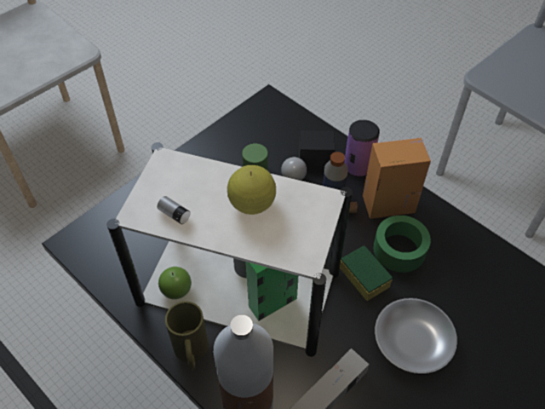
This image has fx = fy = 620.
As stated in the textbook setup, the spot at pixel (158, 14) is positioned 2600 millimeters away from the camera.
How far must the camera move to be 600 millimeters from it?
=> 2000 millimeters.
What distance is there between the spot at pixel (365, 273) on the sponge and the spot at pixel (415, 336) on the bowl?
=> 136 millimeters.
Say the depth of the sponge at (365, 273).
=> 1099 millimeters.
